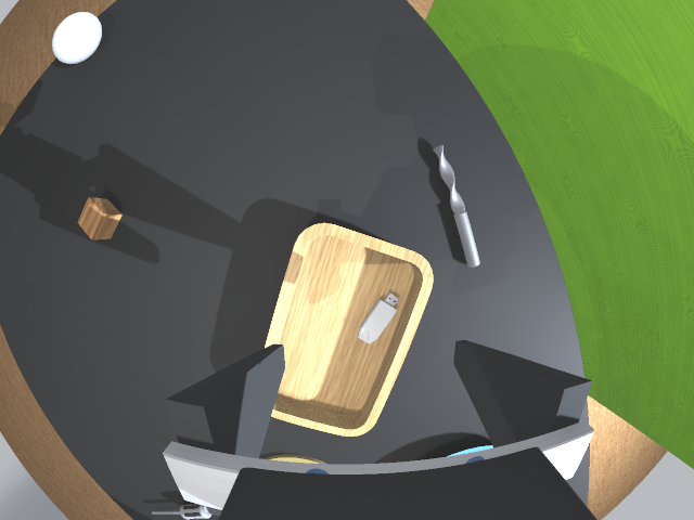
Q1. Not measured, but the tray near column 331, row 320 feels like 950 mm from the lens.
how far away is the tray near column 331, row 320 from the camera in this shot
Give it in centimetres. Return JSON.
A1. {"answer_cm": 19.4}

